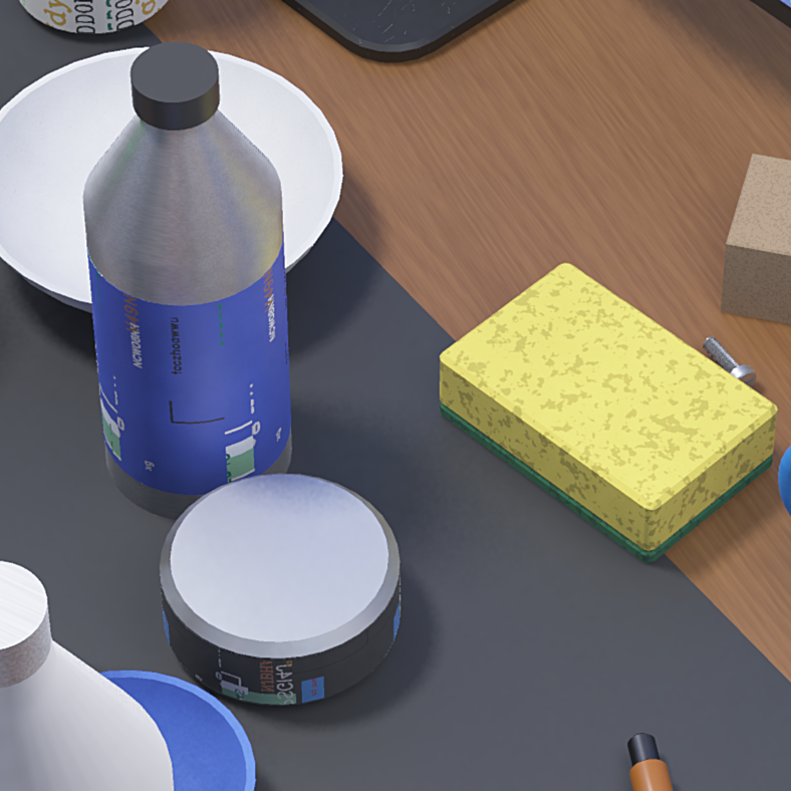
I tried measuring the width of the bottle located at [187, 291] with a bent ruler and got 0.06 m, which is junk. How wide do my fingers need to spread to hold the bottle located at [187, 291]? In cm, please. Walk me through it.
Distance from the camera ≈ 138.1 cm
Endpoints: (91, 287), (284, 271)
Size in the image = √((284 - 91)² + (287 - 271)²) = 194 px
Focal length ≈ 3940 px
Physical size = distance from the camera · size in the image / focal length = 138.1 · 194 / 3940 = 6.8 cm
